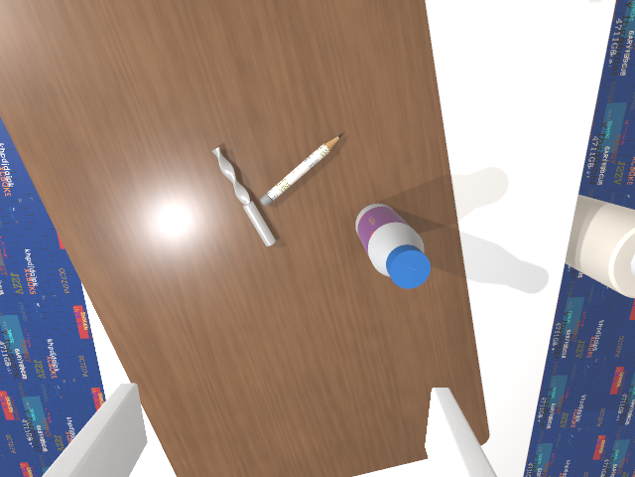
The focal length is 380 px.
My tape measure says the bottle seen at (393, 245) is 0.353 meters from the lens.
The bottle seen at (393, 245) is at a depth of 0.353 meters.
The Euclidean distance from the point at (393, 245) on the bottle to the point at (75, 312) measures 1.564 meters.
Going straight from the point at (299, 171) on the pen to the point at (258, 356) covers 0.26 meters.
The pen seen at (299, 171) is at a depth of 0.443 meters.
